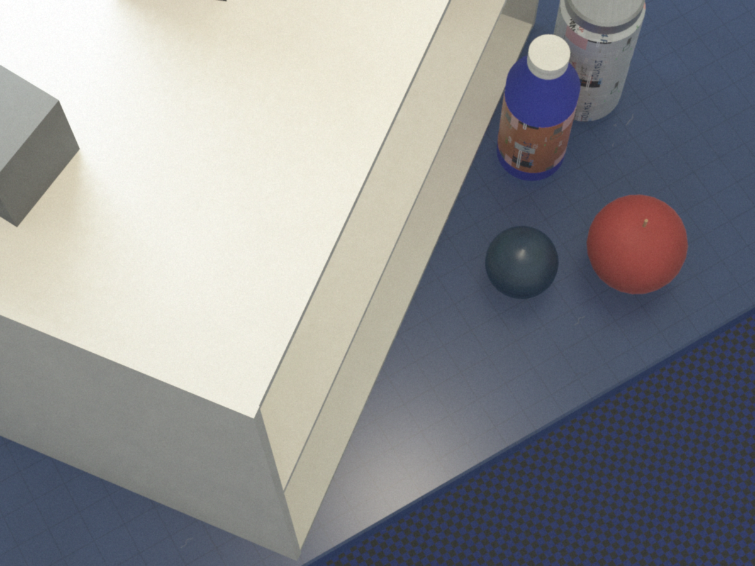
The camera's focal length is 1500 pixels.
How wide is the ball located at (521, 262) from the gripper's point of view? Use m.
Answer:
Approximately 0.056 metres
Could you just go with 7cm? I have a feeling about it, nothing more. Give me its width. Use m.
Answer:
Approximately 0.056 metres
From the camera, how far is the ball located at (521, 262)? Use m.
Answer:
Approximately 1.131 metres
